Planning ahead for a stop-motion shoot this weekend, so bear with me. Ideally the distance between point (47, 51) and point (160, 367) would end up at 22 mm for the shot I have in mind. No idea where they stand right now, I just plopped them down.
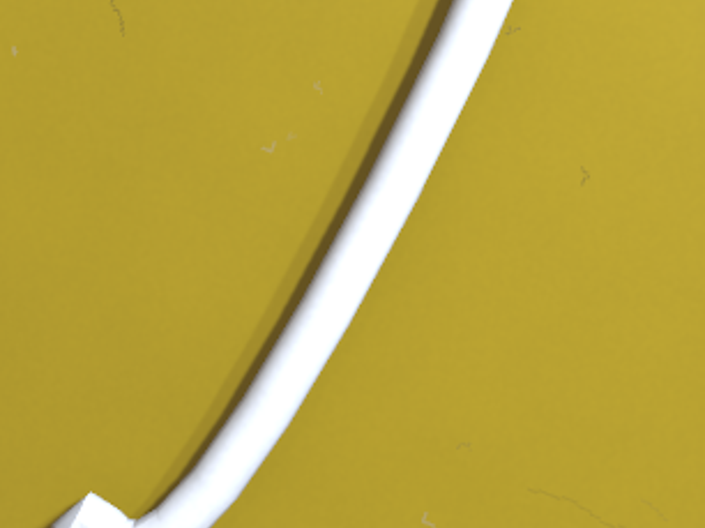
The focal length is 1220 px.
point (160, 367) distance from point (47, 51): 35 mm
